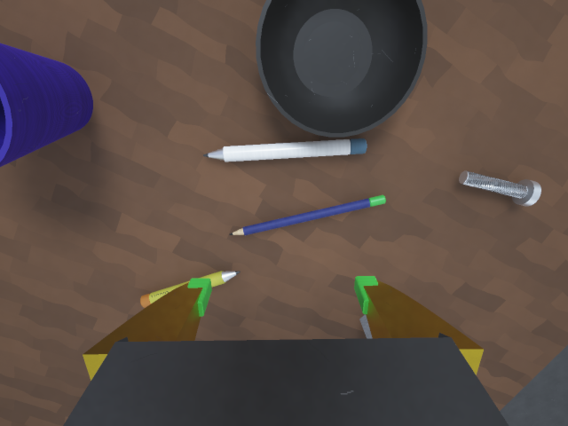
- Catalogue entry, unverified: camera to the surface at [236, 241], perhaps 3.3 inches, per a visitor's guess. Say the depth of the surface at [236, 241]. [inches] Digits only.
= 12.1
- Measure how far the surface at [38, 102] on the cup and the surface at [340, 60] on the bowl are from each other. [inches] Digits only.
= 7.9
